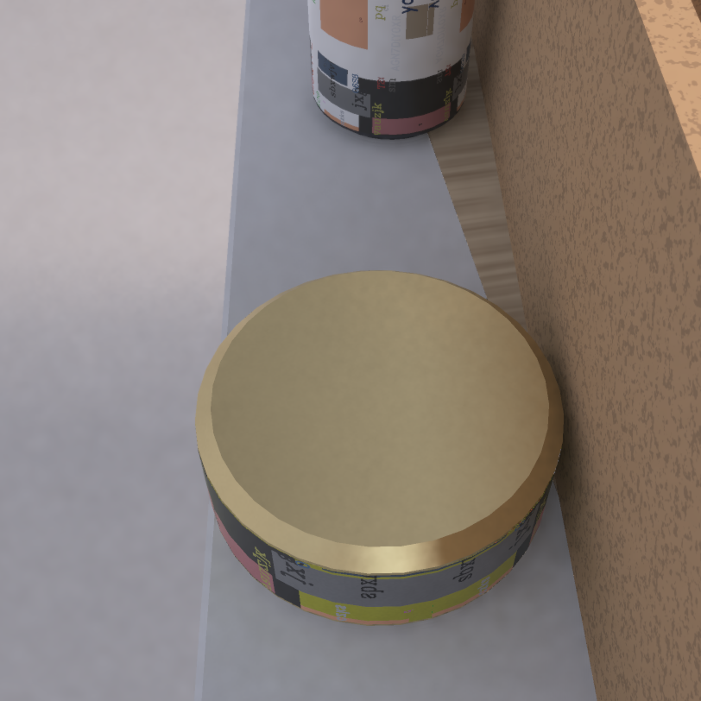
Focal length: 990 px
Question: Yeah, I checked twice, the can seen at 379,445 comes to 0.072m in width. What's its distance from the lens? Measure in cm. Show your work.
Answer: Physical size ≈ 7.2 cm, as given
Edge pixels: (198, 448), (561, 448)
Apparent size = 561 − 198 = 363 px
Distance from the camera = focal length × physical size / apparent size = 990 × 7.2 / 363 = 19.6 cm
